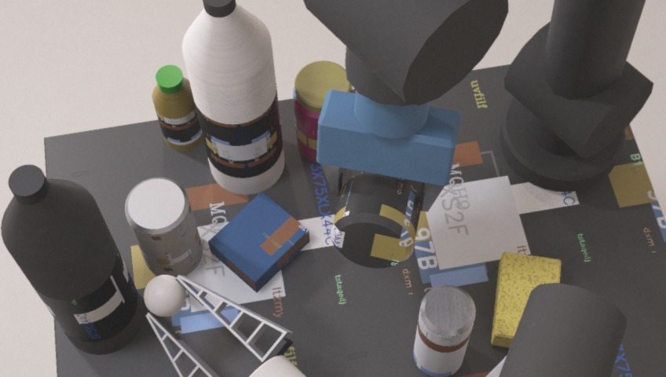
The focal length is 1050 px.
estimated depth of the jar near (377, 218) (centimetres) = 91.7
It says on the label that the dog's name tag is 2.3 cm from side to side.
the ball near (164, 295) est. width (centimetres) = 3.7
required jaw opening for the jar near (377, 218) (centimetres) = 7.4
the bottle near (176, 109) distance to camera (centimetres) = 116.6
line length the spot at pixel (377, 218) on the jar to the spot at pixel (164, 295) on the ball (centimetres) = 21.8
